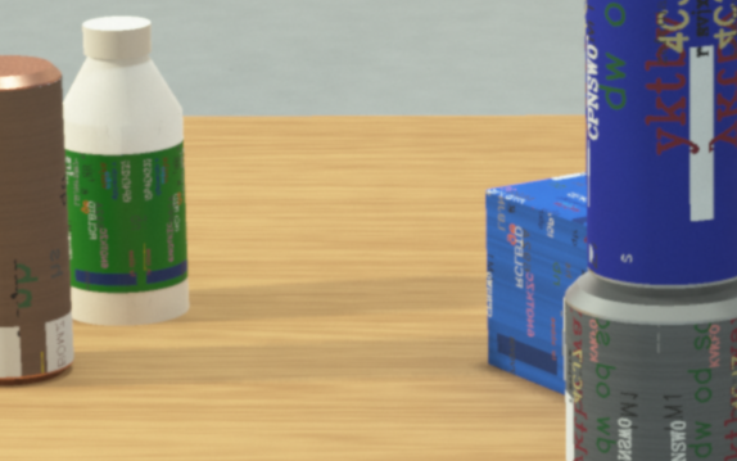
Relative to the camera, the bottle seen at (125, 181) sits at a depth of 1.88 m.
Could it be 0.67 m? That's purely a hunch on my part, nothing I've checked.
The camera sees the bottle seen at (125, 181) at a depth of 1.88 m.
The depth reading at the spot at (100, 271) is 1.89 m.
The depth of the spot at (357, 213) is 2.08 m.
